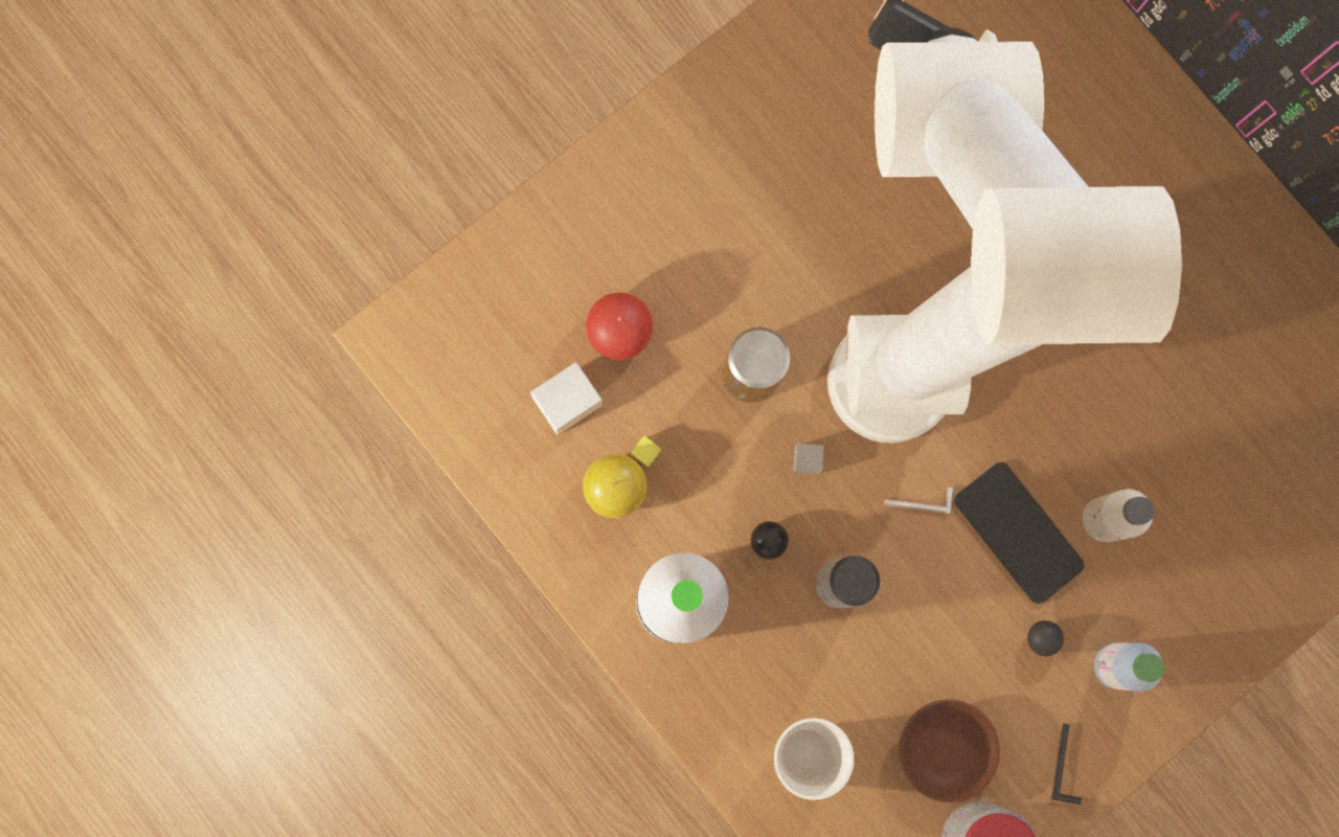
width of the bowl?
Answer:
0.11 m
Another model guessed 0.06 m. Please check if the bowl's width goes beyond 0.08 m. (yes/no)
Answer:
yes
